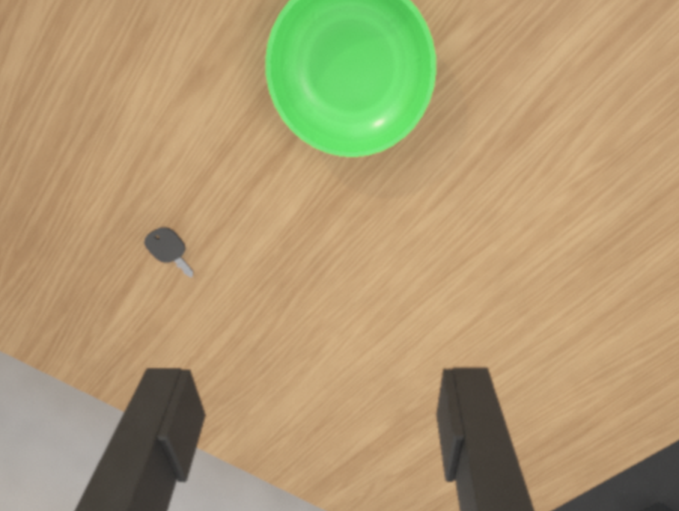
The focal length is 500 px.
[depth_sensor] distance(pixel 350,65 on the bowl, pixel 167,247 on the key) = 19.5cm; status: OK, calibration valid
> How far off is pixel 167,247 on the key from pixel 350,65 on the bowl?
19.5cm.
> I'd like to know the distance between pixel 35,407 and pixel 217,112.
Around 43.3cm.
